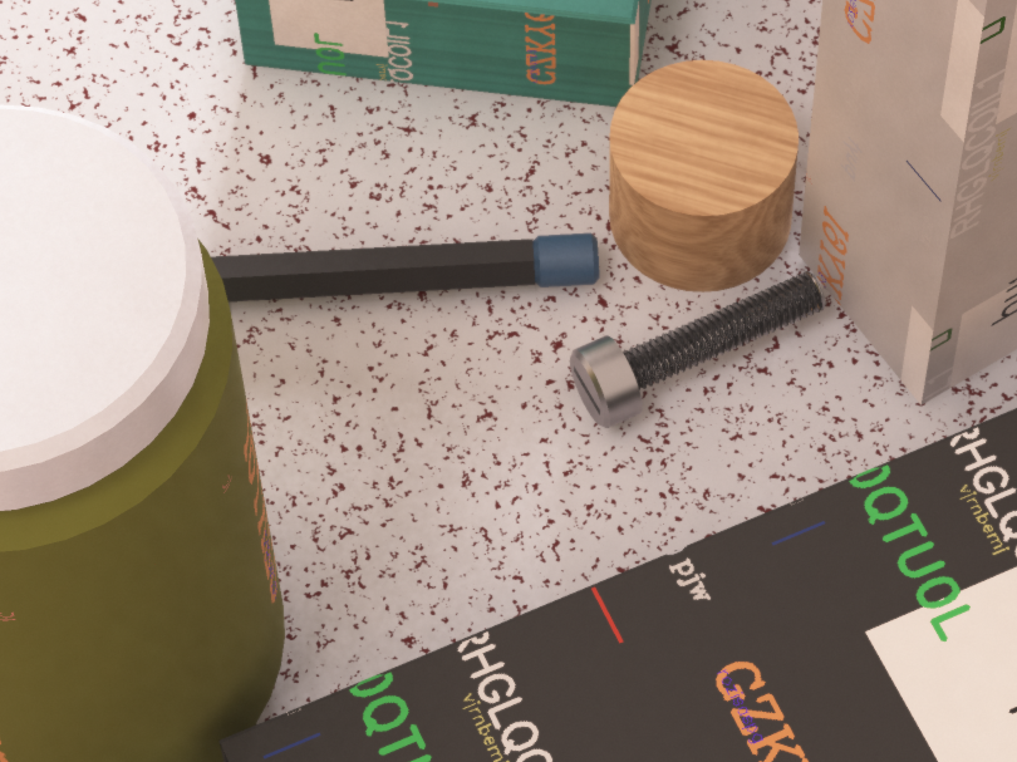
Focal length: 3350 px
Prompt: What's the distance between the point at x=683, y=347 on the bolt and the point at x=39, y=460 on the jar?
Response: Close to 16.5 cm.

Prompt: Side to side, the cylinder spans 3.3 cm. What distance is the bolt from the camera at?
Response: That's 59.2 cm.

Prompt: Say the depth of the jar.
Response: 45.5 cm from the camera.

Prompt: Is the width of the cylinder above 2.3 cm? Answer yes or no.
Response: Yes.

